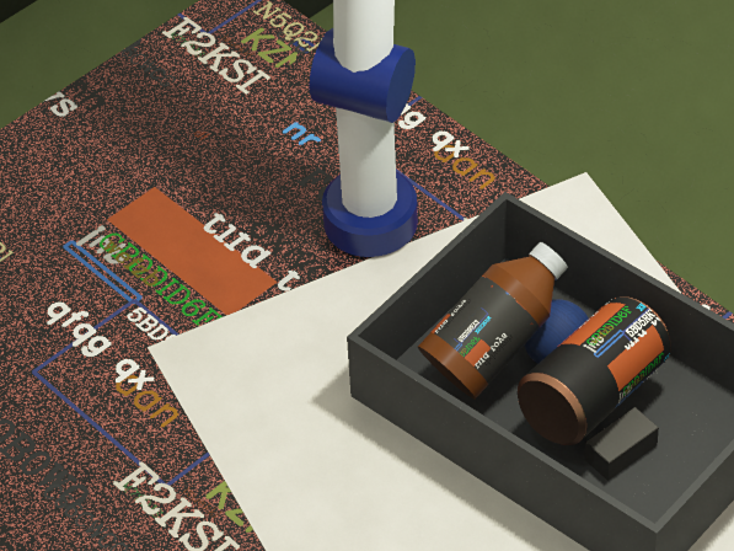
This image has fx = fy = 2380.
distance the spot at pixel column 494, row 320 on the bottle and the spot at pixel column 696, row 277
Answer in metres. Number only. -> 1.29
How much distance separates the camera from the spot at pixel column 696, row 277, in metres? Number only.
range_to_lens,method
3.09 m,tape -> 3.09
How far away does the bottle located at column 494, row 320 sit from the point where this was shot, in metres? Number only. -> 1.84
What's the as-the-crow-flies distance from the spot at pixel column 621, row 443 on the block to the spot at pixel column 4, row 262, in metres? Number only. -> 0.56
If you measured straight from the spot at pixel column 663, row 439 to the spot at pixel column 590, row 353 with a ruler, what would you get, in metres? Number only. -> 0.11
